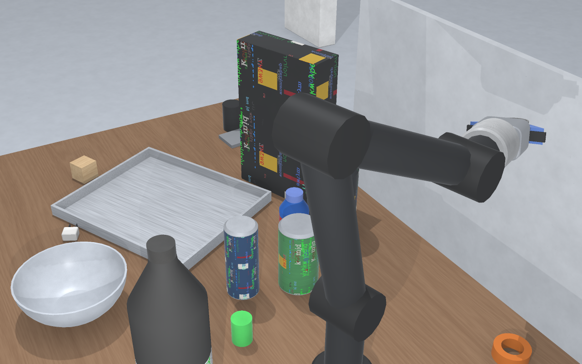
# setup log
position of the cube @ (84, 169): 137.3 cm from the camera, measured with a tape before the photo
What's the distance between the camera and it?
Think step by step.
Depth ≈ 137.3 cm, as given
Answer: 137.3 cm
